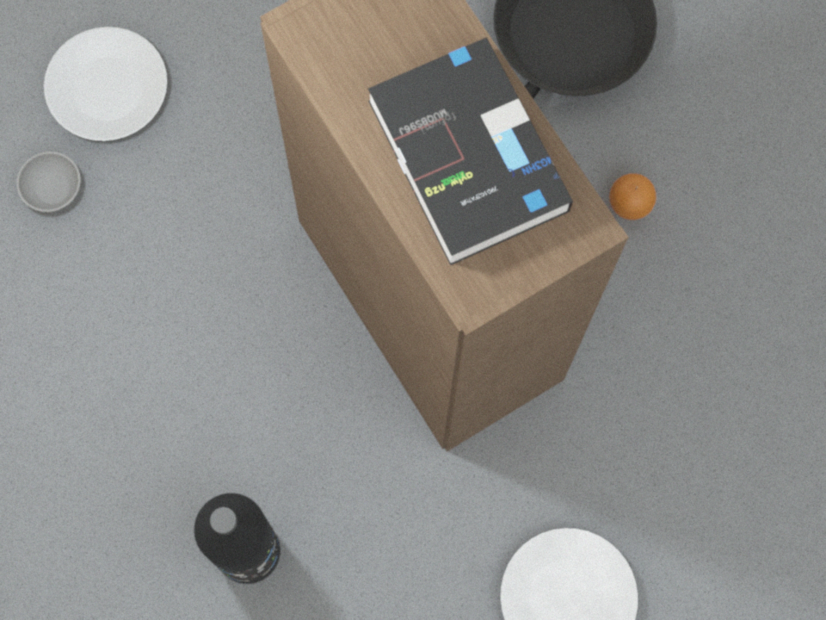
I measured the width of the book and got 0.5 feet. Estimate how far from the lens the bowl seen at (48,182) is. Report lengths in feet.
8.2 feet
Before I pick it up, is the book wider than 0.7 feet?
no
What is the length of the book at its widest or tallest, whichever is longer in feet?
0.7 feet
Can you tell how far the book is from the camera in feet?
5.7 feet
